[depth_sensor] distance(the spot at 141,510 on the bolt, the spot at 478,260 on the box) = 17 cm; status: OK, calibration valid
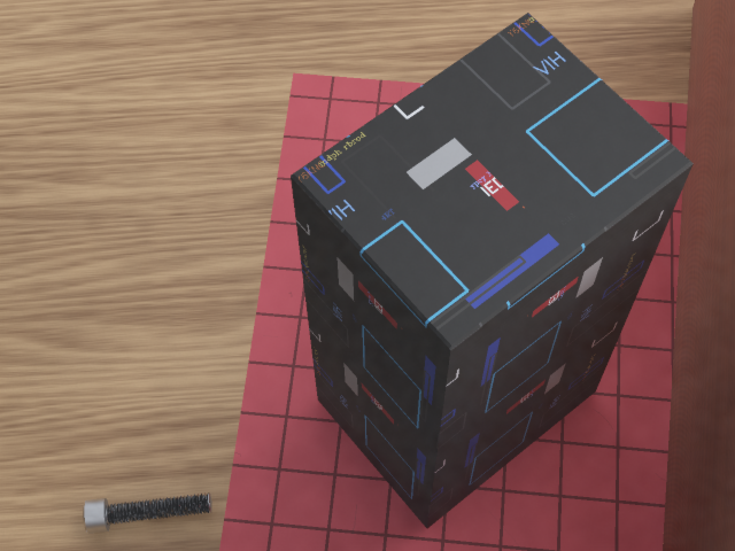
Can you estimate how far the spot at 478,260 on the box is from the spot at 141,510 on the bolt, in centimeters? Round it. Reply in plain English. According to the information above, 17 cm.
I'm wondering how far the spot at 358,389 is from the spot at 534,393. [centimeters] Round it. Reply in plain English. I get 5 cm.
